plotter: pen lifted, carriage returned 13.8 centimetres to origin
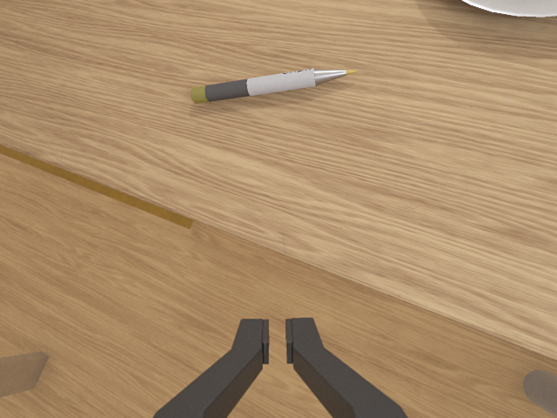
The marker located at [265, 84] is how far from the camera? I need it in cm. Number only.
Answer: 29.3
